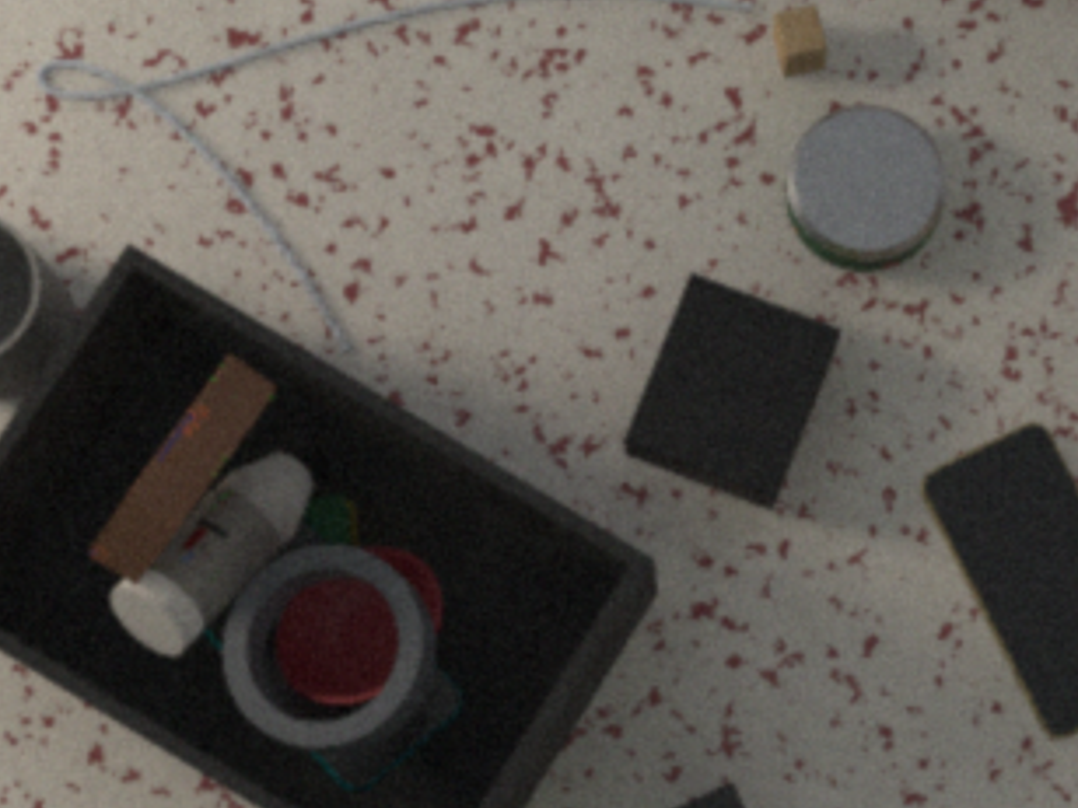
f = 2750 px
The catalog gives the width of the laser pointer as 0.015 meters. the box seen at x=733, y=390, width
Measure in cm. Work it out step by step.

Distance: about 142.9 cm
Edge pixels: (654, 361), (808, 421)
Size in the image = sqrt((808 - 654)^2 + (421 - 361)^2) = 165 px
True size = distance * size in the image / focal length = 142.9 * 165 / 2750 = 8.6 cm
